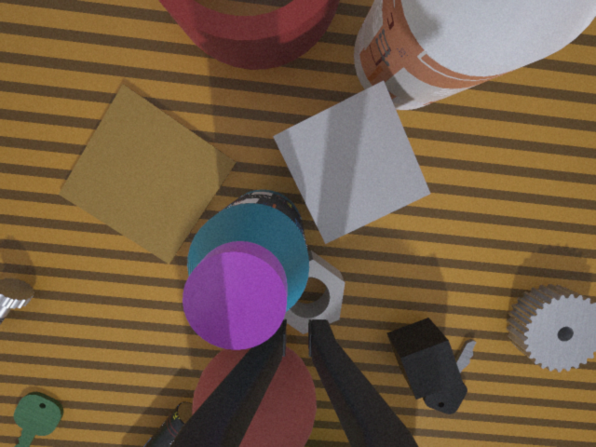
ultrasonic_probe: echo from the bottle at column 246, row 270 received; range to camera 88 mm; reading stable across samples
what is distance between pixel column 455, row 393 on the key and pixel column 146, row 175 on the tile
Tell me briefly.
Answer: 211 mm
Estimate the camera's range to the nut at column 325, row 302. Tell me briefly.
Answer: 181 mm.
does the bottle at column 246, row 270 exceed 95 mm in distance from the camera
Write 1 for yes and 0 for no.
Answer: 0
